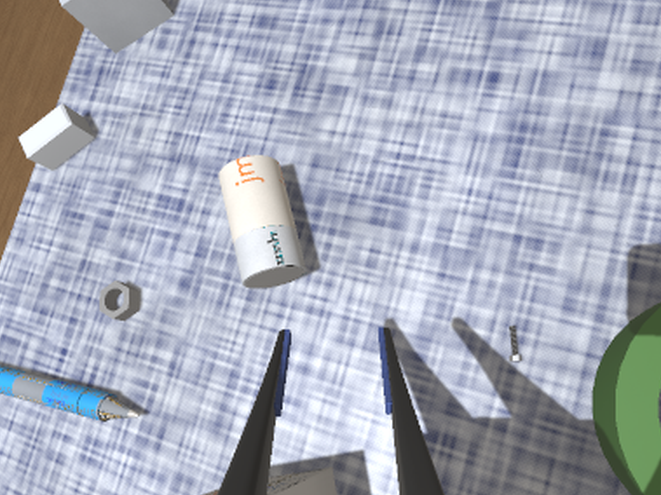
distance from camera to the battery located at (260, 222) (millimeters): 265
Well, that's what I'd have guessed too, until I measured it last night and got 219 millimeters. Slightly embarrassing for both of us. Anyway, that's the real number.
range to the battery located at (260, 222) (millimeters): 219
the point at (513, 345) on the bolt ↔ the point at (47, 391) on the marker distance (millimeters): 205
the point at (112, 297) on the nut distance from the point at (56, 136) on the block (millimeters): 86
